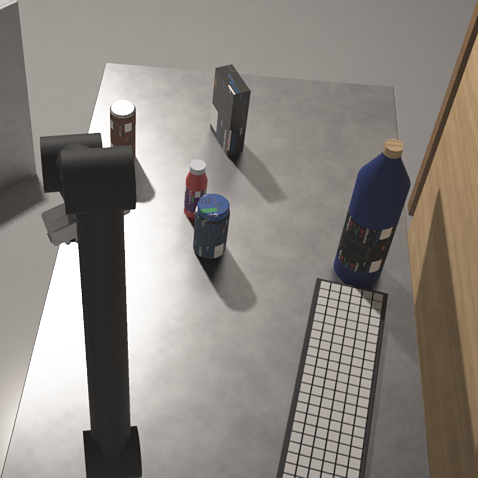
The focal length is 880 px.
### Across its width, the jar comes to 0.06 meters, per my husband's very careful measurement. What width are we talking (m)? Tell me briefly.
0.06 meters, going by the figure you gave.

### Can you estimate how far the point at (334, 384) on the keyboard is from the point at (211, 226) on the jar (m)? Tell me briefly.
0.35 meters

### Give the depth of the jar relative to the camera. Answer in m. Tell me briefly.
It's 1.57 meters away.

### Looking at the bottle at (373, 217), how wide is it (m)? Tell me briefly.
0.08 meters wide.

